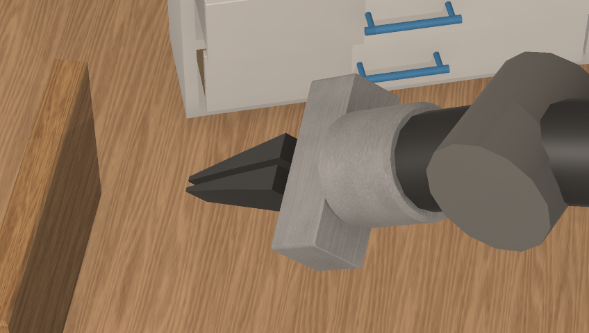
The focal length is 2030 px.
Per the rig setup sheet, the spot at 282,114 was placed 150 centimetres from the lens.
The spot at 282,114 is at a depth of 150 centimetres.
